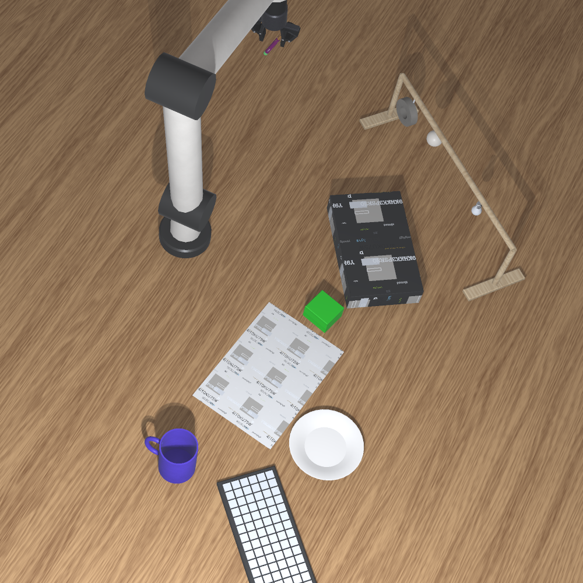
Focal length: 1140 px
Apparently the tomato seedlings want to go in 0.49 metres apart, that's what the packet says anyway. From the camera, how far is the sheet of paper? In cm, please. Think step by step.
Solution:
Physical size ≈ 20.8 cm
Endpoints: (232, 346), (305, 402)
Size in the image = √((305 − 232)² + (402 − 346)²) = 92 px
Distance = focal length × physical size ÷ size in the image = 1140 × 20.8 ÷ 92 = 257.7 cm
